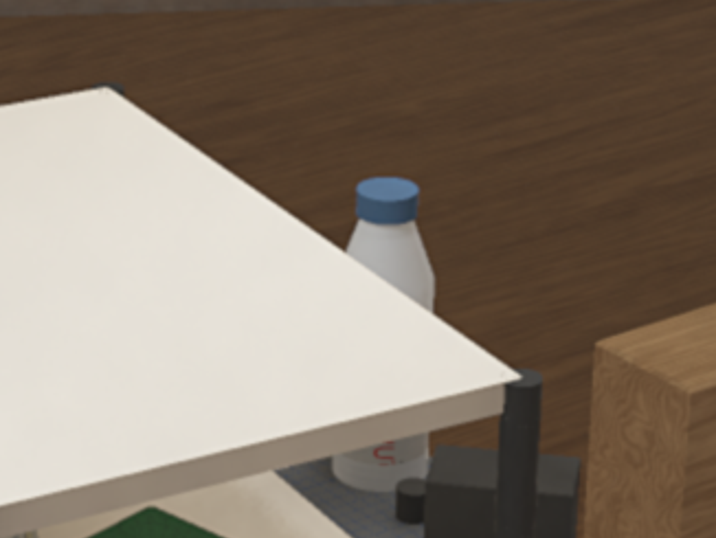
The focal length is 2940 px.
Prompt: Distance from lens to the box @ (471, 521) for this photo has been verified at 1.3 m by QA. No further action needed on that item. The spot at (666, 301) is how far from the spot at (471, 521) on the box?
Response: 2.189 m.

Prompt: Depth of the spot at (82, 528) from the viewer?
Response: 1.33 m.

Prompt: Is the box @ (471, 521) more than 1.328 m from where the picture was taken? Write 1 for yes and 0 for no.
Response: 0

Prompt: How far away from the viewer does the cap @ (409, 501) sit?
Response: 1.364 m.

